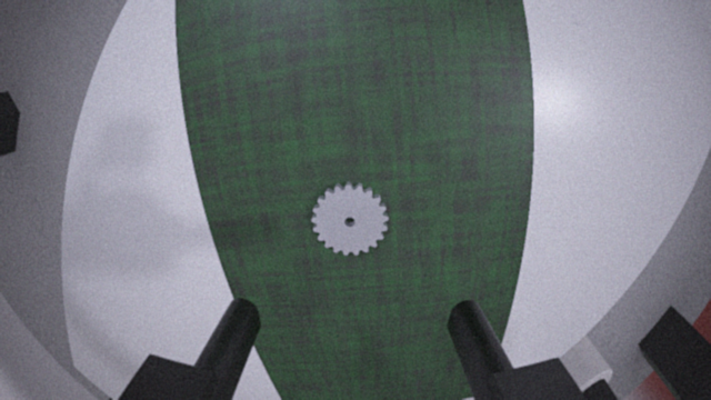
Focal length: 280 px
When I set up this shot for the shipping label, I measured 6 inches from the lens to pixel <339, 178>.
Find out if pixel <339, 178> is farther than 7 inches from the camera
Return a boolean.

False

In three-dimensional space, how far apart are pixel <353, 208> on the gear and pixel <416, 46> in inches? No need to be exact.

4 inches

